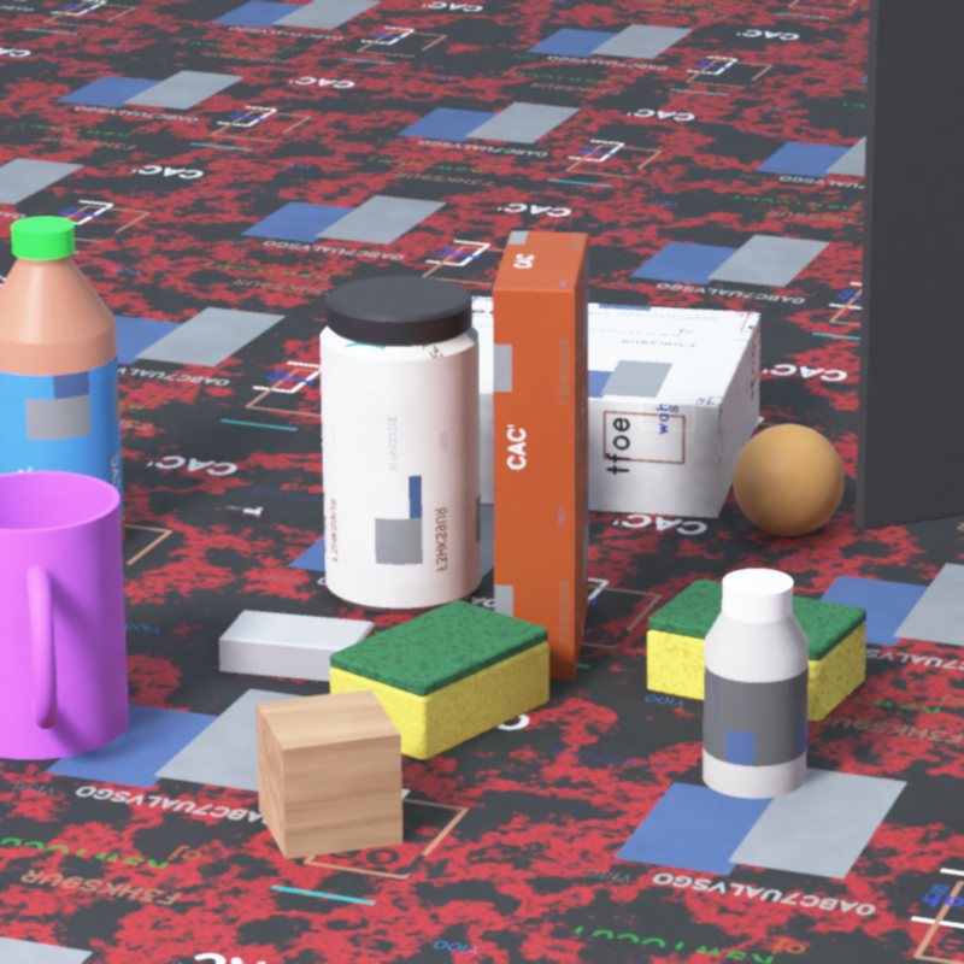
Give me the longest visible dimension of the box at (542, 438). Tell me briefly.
The overall length of the box at (542, 438) works out to 18 centimeters.
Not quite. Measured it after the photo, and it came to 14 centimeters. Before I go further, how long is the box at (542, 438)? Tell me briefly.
The span of the box at (542, 438) along its longest direction is 14 centimeters.
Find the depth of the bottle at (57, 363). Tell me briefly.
The distance between the lens and the bottle at (57, 363) is 144 centimeters.
